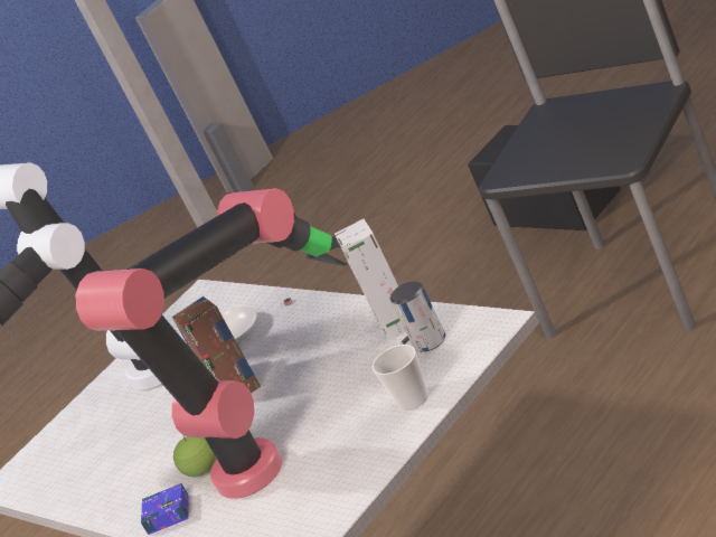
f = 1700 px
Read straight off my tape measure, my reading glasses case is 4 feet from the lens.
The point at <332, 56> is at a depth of 20 feet.
